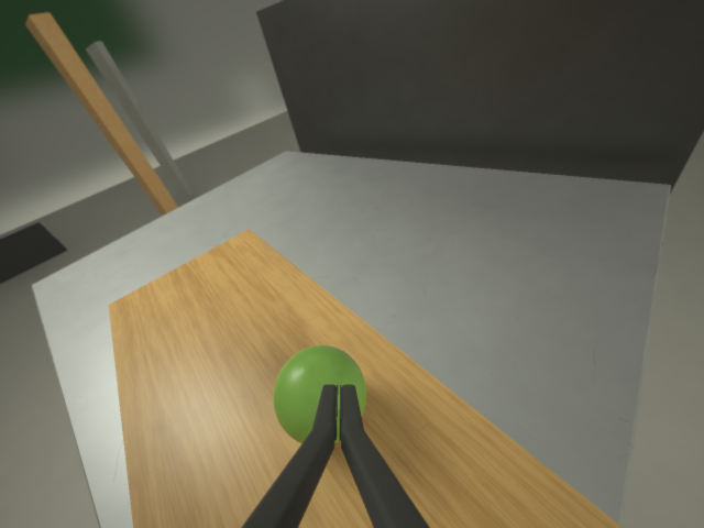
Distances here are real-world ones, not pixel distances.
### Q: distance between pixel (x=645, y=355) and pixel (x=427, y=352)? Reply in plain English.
I'd say 158 millimetres.

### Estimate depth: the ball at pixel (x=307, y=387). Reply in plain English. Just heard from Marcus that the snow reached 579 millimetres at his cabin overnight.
Close to 181 millimetres.

